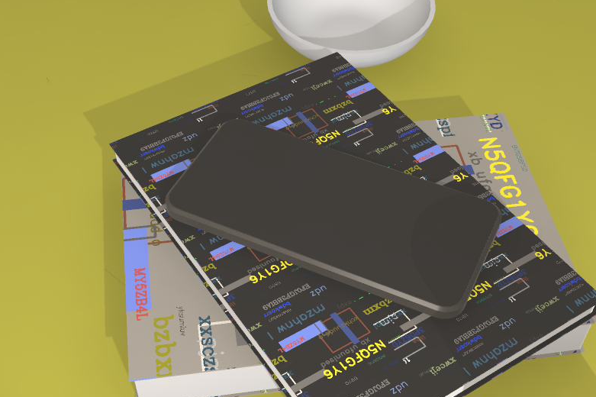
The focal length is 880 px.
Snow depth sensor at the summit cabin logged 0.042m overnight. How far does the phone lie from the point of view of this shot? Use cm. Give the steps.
Actual size: about 14.8 cm
Endpoints: (194, 159), (481, 266)
Size in pixels = sqrt((481 - 194)^2 + (266 - 159)^2) = 306 px
Distance from the camera = focal length * actual size / size in pixels = 880 * 14.8 / 306 = 42.6 cm
